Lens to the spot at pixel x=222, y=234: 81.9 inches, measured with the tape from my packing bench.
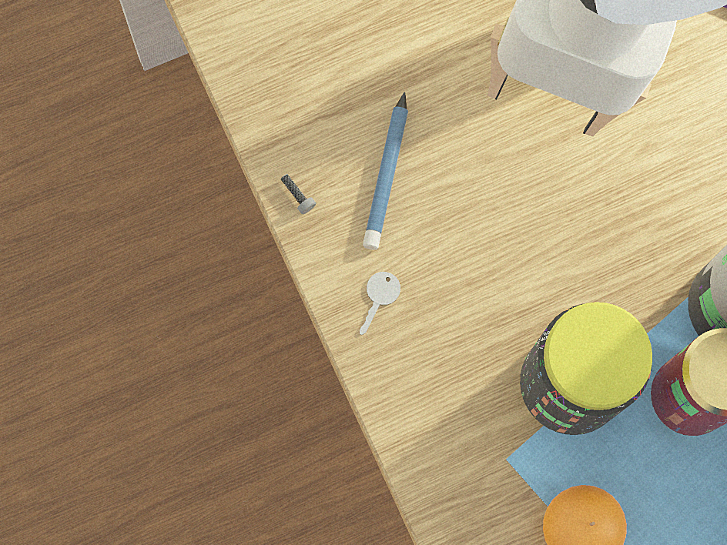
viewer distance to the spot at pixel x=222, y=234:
81.9 inches.
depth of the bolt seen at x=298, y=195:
49.2 inches.
